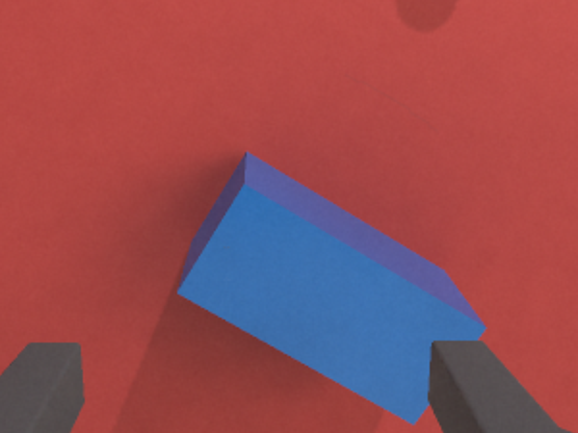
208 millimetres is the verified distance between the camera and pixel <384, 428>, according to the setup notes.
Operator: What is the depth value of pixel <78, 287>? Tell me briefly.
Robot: 194 millimetres.
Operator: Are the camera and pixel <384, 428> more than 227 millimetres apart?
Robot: No.
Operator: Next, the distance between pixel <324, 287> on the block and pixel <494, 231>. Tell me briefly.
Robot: 60 millimetres
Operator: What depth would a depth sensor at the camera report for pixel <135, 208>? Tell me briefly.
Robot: It's 189 millimetres away.
